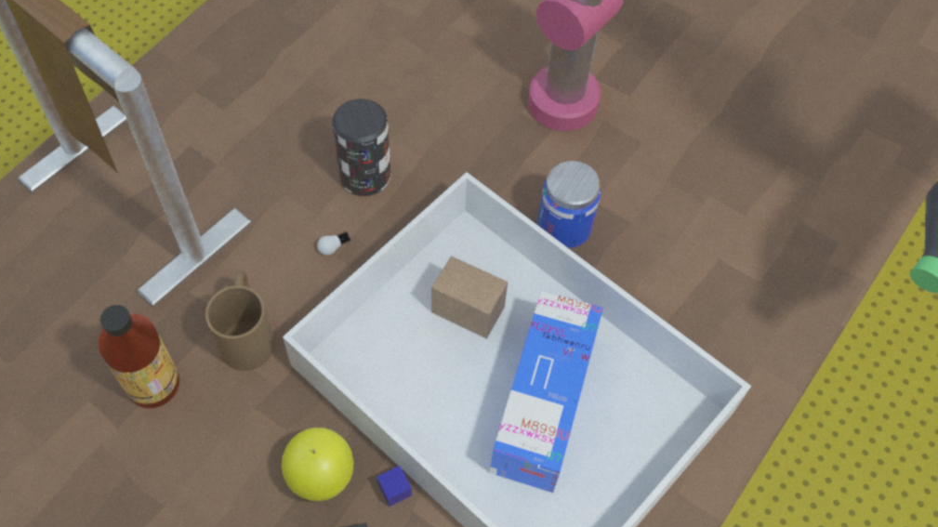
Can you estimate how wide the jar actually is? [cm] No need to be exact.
6

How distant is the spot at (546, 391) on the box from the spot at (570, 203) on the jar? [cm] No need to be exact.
22

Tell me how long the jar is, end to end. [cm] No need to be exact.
10

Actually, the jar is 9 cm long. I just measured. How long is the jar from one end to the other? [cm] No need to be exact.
9

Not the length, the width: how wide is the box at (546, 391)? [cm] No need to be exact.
6

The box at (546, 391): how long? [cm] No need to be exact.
19

